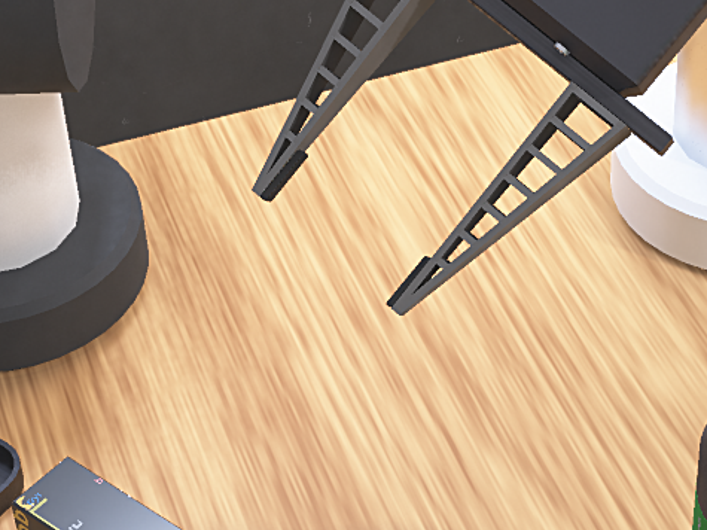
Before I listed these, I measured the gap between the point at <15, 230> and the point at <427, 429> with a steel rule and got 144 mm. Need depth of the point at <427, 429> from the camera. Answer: Approx. 636 mm.
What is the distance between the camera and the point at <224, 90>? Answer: Approx. 1104 mm.
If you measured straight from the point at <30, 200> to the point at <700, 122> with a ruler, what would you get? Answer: Approx. 218 mm.
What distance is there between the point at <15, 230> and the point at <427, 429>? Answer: 144 mm.
